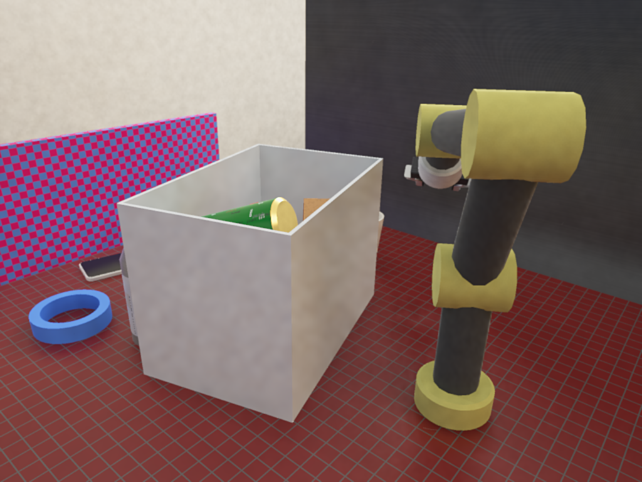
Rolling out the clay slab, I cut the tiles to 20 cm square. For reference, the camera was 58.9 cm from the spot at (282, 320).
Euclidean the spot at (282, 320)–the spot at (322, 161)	38.2 cm
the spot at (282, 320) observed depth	58.9 cm
